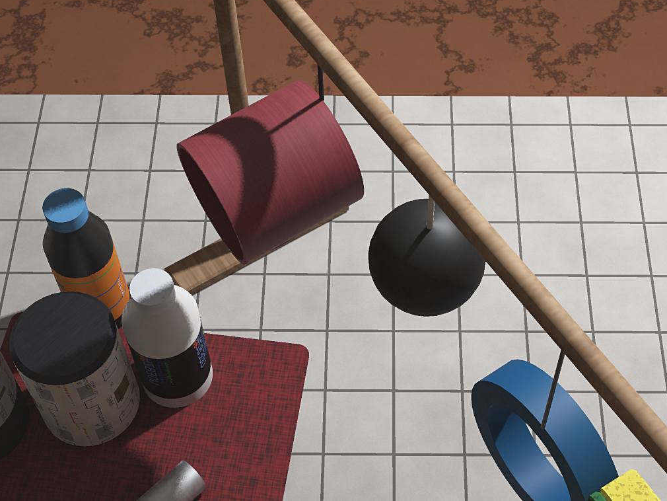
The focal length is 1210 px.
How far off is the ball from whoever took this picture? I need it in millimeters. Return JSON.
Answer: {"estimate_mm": 654}
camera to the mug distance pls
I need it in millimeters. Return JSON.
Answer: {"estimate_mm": 694}
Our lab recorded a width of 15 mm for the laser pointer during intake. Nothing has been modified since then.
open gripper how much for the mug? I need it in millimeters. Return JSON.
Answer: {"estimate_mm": 80}
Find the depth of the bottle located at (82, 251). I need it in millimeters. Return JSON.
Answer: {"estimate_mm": 877}
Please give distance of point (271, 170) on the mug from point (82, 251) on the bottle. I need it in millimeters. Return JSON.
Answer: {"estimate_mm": 242}
